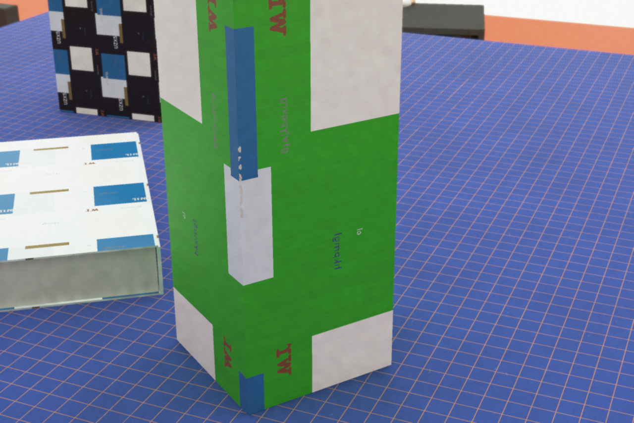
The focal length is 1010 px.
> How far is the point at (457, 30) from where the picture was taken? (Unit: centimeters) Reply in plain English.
The camera is 216.2 centimeters from the point at (457, 30).
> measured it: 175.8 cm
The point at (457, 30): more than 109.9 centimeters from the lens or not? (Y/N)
Y
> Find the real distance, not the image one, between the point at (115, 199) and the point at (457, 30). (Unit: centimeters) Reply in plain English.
Straight line: 136.5 centimeters.
